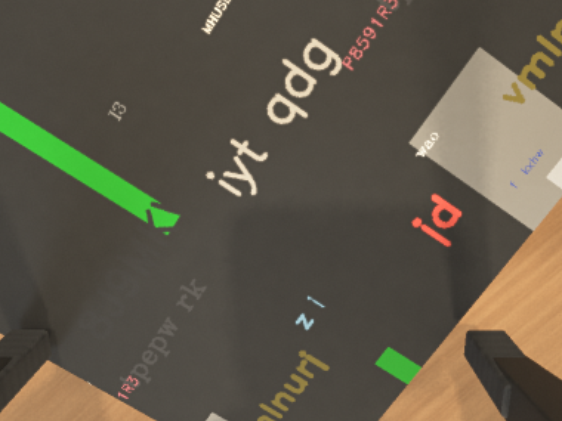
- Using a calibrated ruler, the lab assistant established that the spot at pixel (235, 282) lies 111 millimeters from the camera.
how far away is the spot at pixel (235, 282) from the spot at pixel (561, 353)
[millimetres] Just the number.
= 109
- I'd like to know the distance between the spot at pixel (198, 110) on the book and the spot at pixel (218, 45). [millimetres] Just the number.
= 16
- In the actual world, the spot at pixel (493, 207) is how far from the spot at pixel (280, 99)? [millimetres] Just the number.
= 60
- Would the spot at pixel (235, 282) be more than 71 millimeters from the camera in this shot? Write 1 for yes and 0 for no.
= 1
